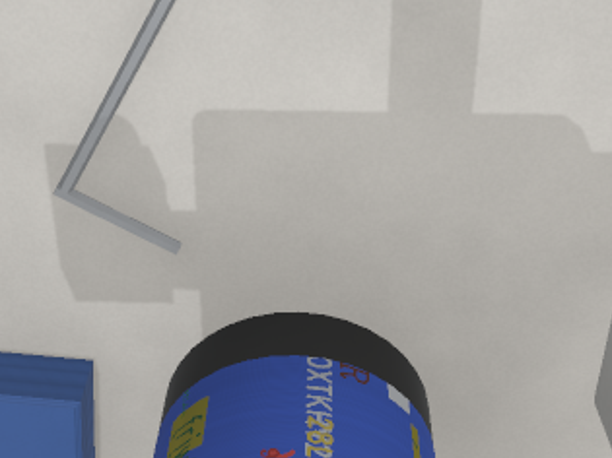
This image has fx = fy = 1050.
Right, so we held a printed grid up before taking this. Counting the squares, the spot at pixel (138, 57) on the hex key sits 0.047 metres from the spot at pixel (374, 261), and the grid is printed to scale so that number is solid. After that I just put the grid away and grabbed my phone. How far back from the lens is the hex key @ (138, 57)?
approx. 0.14 metres
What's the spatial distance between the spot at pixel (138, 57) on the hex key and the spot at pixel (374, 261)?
0.047 metres
